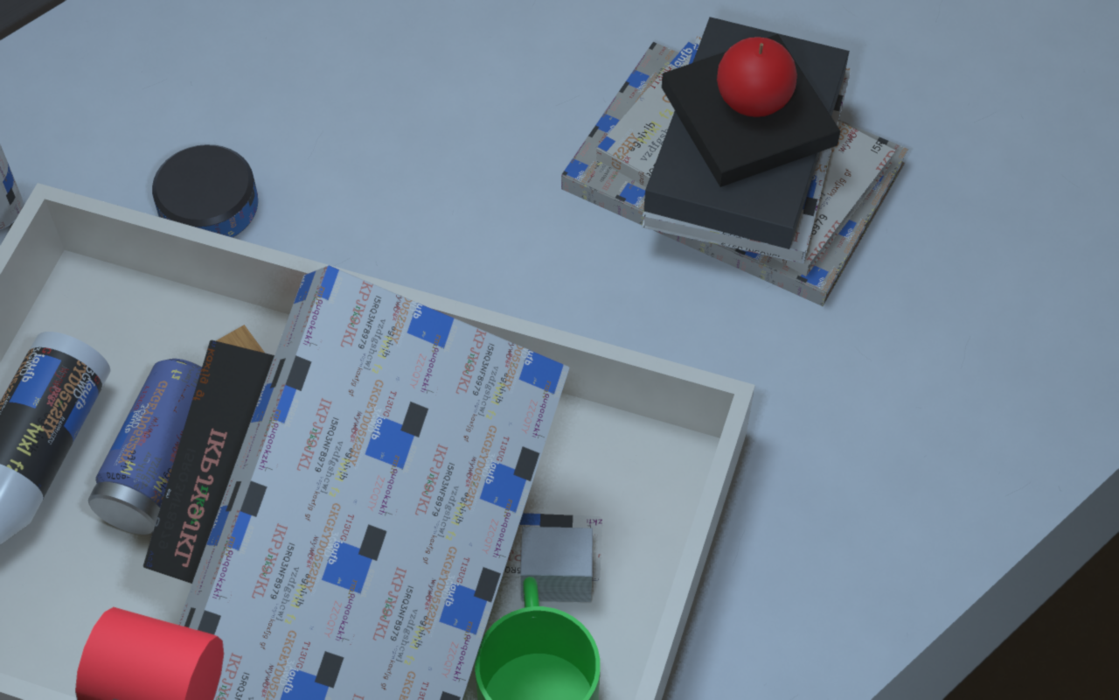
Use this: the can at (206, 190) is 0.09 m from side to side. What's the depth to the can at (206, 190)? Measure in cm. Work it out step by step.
Physical size = 9.0 cm (given)
Endpoints: (156, 172), (257, 200)
Apparent size = sqrt((257 - 156)^2 + (200 - 172)^2) = 105 px
Focal length: about 1880 px
Depth = focal length * physical size / apparent size = 1880 * 9.0 / 105 = 161.1 cm
